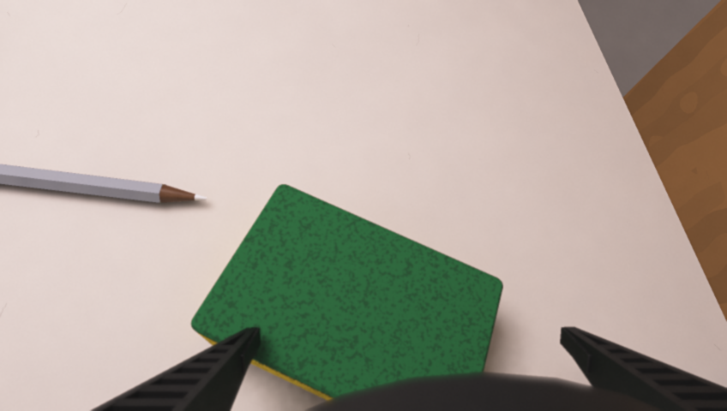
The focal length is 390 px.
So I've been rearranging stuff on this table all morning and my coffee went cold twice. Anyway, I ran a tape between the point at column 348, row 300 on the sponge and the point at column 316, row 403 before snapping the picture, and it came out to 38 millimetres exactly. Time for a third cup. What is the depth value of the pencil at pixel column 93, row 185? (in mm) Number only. 142
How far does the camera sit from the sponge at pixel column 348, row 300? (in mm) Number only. 116
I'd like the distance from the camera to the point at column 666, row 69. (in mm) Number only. 524
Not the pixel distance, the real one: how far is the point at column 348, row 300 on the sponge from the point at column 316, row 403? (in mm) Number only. 38
